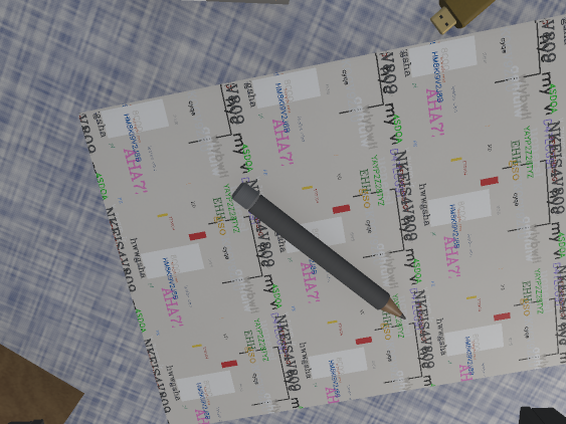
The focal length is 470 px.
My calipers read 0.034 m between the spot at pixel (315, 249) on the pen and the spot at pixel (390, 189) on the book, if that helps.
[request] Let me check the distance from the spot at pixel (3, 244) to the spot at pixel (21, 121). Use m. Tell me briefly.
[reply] I get 0.051 m.
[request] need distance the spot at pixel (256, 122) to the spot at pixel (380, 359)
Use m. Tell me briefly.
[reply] 0.101 m
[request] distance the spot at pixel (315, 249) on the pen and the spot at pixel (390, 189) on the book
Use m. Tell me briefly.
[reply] I get 0.034 m.
